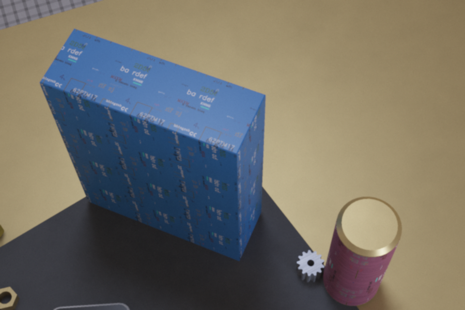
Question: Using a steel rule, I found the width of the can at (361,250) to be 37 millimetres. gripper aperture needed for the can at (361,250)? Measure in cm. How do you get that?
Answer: True span ~ 3.7 cm (given)
No estimate is needed, so the answer is 3.7 cm.
